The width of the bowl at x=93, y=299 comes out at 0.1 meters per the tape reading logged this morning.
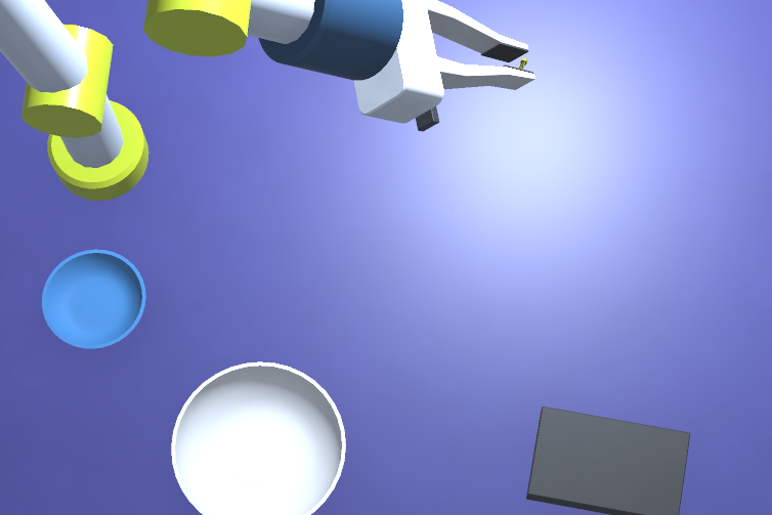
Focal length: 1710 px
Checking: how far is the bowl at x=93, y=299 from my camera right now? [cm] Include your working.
Physical size ≈ 10.0 cm (from the question)
Opposite edges: (57, 335), (130, 262)
Apparent size = √((130 − 57)² + (335 − 262)²) = 103 px
Distance = focal length × physical size / apparent size = 1710 × 10.0 / 103 = 166.0 cm
